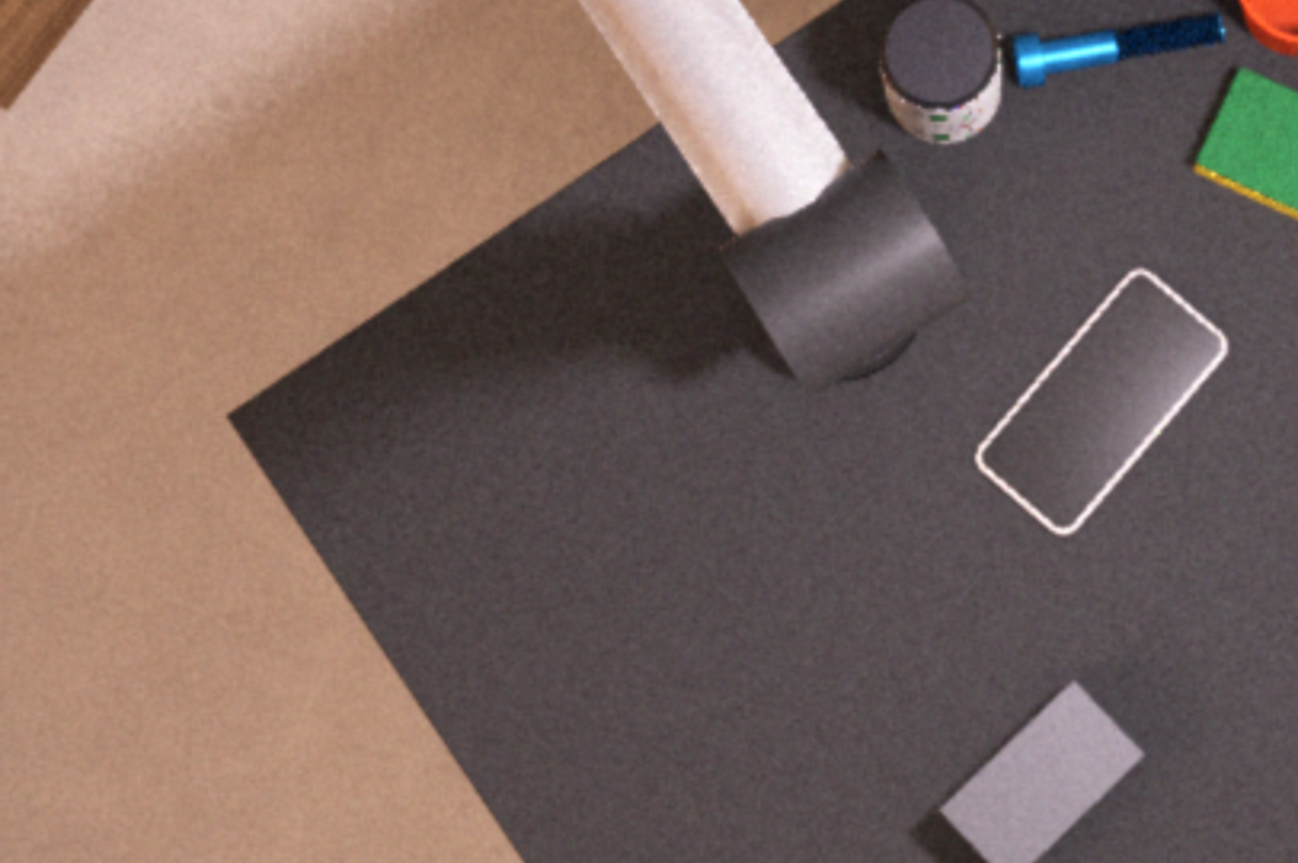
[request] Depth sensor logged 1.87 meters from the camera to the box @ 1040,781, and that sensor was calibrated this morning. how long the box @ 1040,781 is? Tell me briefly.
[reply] 0.1 meters.
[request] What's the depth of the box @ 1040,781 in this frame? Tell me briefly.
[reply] The camera is 1.87 meters from the box @ 1040,781.
